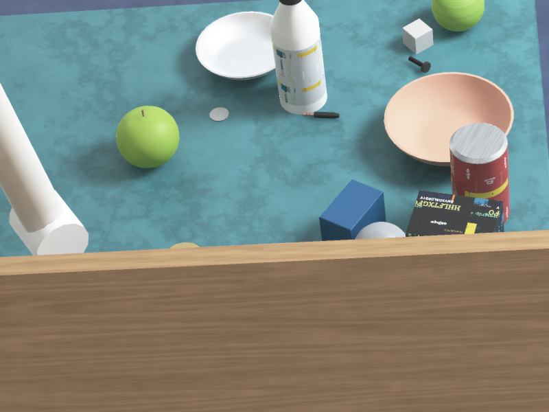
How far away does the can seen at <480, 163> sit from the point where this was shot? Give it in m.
It's about 2.43 m away.

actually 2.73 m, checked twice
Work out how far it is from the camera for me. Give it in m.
The camera is 2.73 m from the can seen at <480, 163>.

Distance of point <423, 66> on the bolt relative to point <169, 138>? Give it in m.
0.38 m

